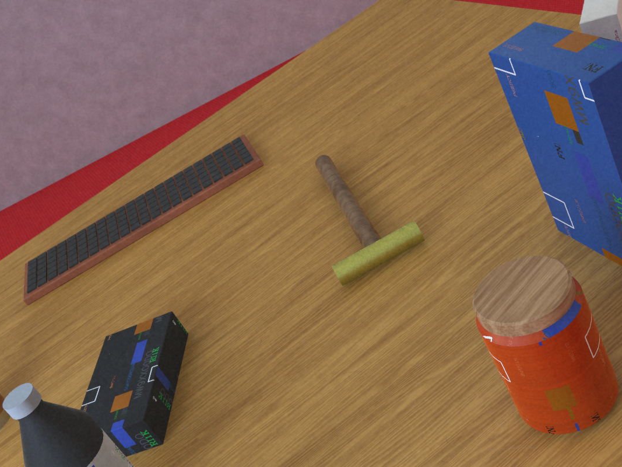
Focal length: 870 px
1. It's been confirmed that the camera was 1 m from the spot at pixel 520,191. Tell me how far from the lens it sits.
1 m
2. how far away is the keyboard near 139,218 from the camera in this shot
1.403 m
